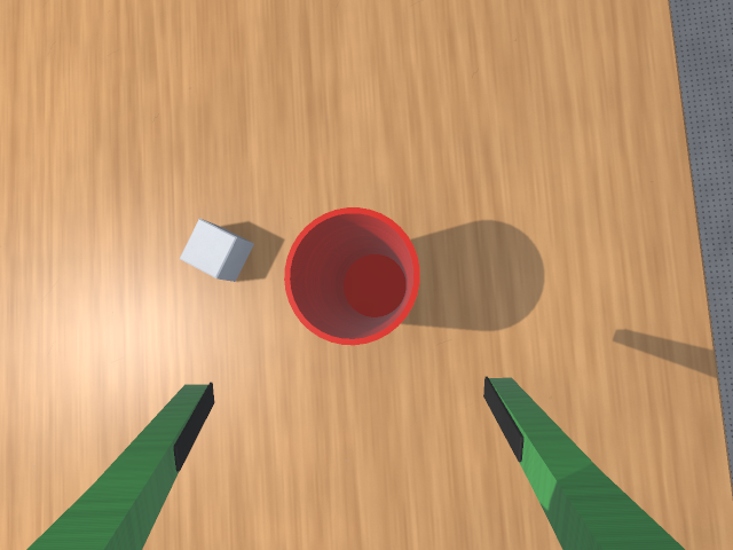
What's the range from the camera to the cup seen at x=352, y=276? about 318 mm
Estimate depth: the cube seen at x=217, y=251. about 307 mm
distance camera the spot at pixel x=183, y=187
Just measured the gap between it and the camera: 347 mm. 347 mm
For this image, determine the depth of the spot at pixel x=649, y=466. about 283 mm
